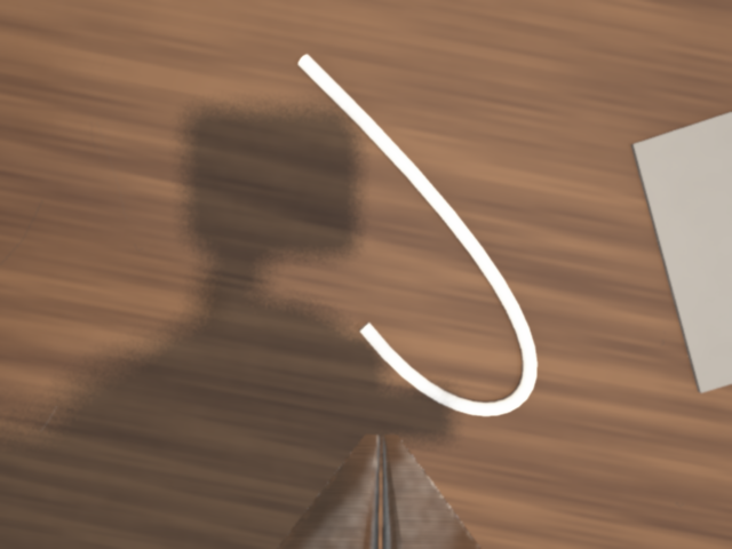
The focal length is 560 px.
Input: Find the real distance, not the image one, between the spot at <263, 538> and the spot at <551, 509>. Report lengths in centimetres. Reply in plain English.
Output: Close to 12.2 centimetres.
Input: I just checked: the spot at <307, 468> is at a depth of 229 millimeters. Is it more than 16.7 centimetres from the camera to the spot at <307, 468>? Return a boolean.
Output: True
